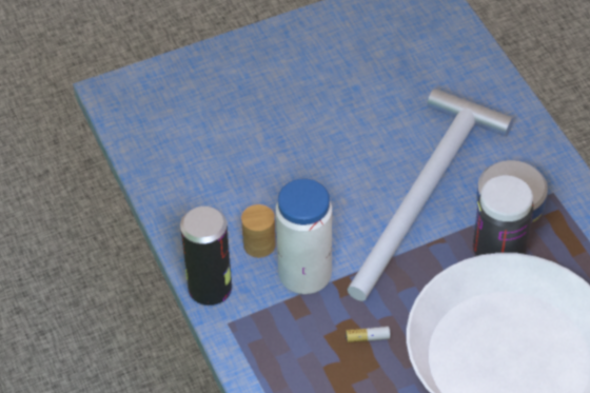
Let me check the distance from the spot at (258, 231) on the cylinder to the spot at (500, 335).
0.31 m
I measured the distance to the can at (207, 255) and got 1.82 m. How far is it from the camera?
1.82 m
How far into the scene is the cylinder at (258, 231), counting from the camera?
1.91 m
